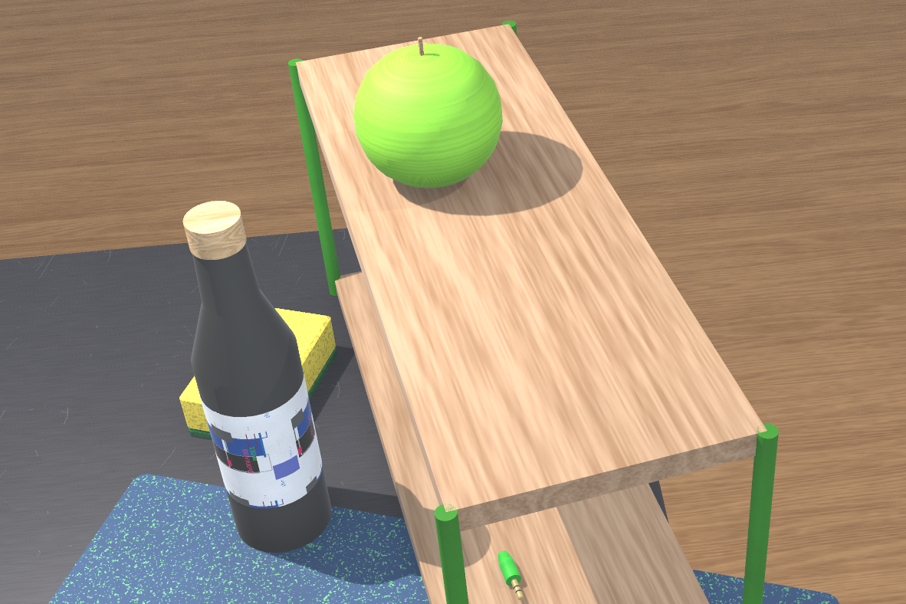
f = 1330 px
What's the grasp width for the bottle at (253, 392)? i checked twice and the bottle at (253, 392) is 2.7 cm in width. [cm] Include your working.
True span: about 2.7 cm (from the question)
There's nothing to calculate: the width is 2.7 cm.
